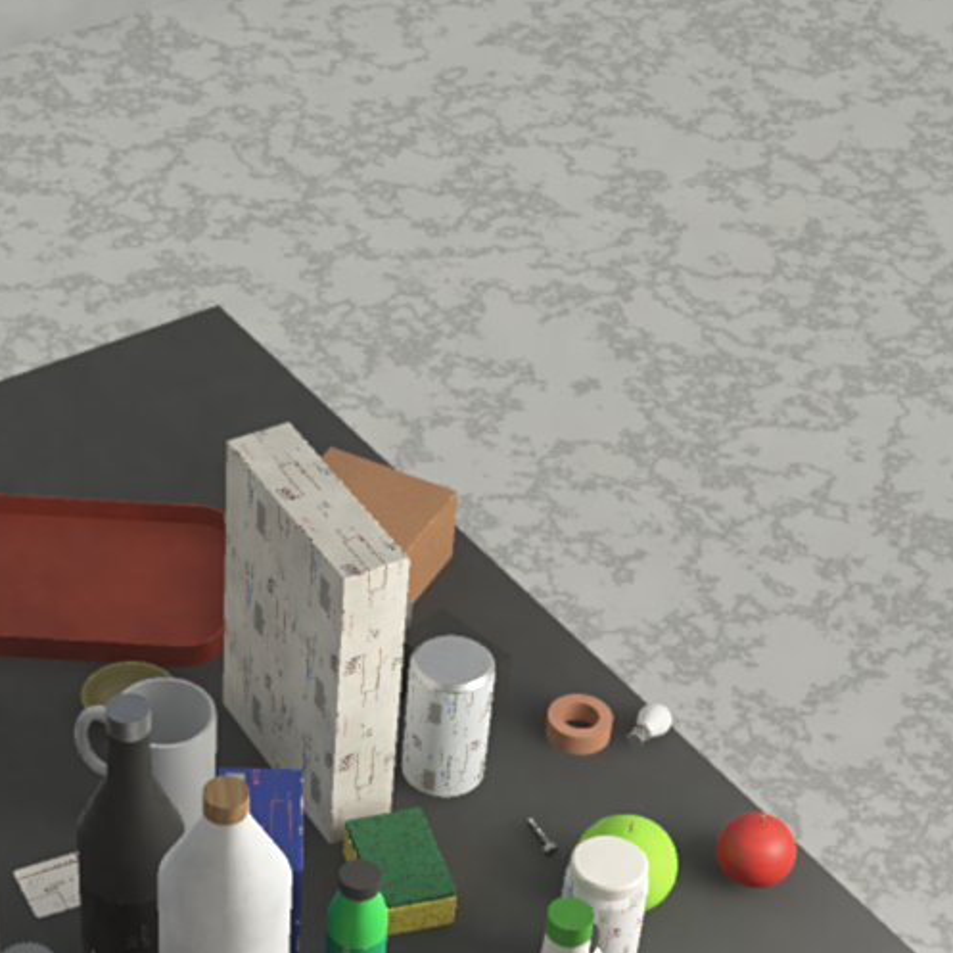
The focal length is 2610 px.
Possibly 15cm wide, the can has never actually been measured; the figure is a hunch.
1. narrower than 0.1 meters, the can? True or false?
True
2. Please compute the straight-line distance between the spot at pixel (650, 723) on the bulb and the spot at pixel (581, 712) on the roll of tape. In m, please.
0.06
